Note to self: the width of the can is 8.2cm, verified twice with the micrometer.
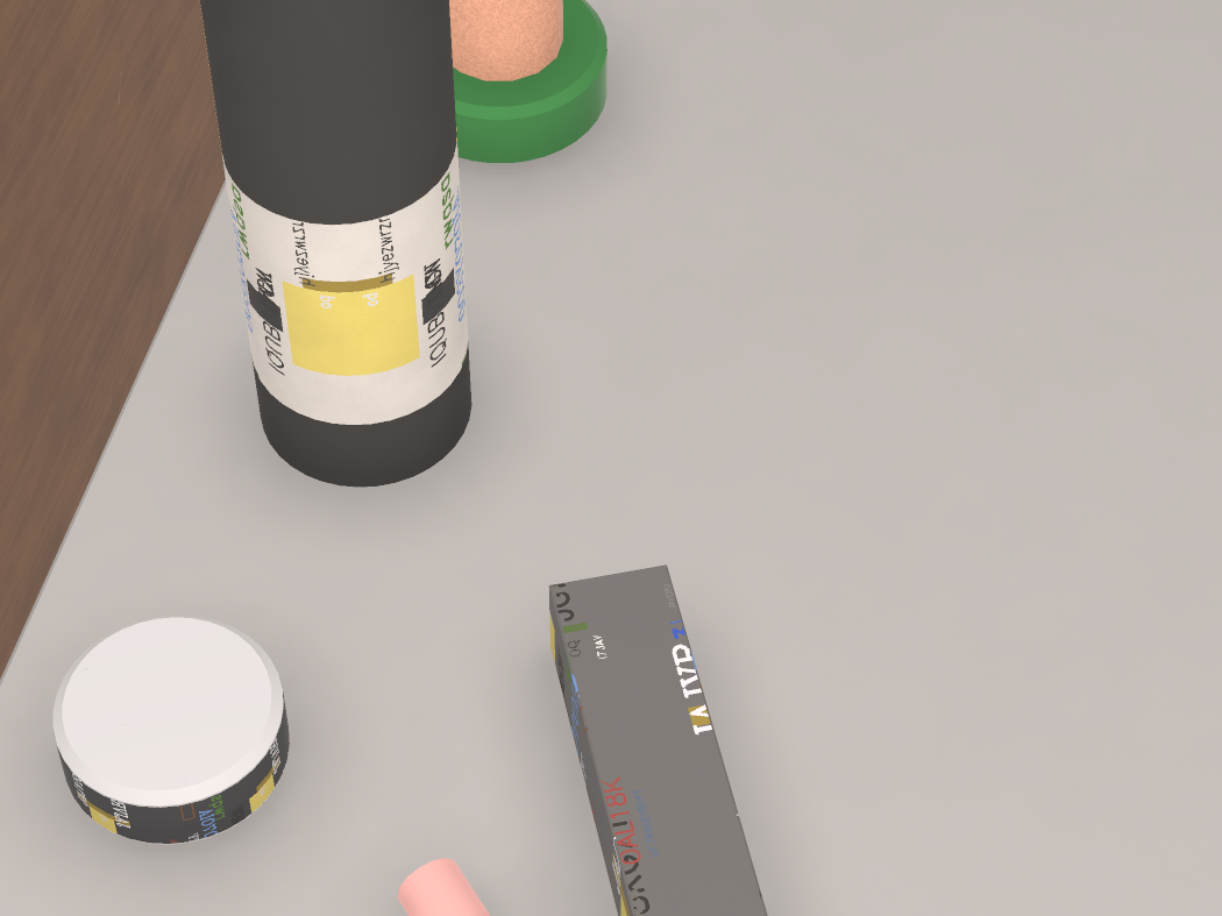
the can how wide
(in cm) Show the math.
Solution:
True span = 8.2 cm, as given
No estimate is needed, so the answer is 8.2 cm.
